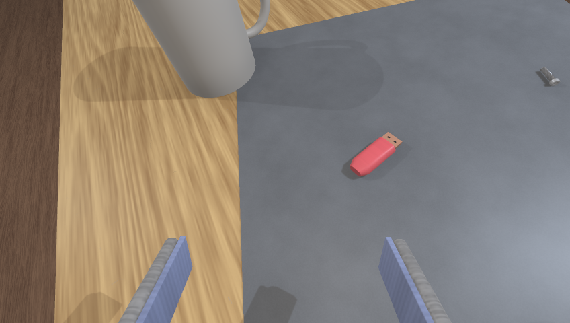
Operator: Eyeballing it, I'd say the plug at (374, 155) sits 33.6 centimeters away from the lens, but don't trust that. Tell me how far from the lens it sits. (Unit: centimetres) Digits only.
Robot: 19.9
